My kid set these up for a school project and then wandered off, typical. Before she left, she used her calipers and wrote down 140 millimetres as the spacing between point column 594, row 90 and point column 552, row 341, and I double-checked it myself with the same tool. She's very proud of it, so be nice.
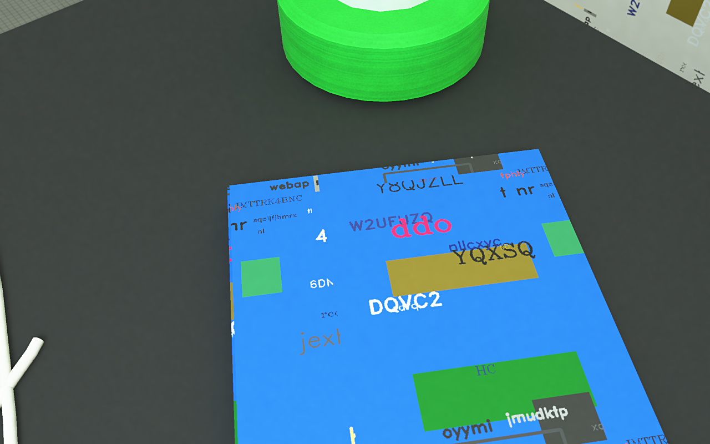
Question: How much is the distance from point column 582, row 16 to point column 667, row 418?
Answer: 457 millimetres.

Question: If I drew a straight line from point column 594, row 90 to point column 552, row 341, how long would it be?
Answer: 140 millimetres.

